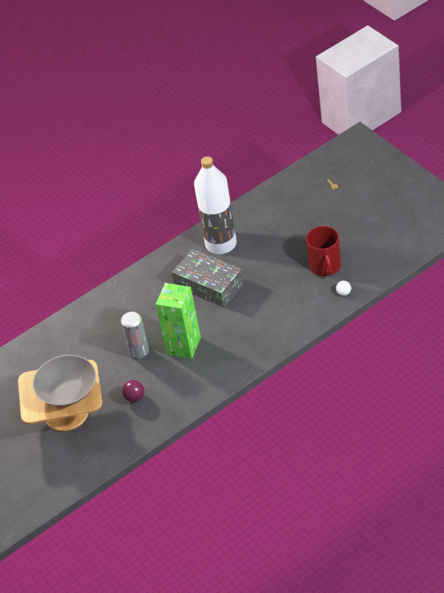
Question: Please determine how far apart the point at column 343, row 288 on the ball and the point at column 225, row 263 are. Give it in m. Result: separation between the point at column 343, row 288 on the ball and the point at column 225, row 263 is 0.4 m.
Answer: 0.4

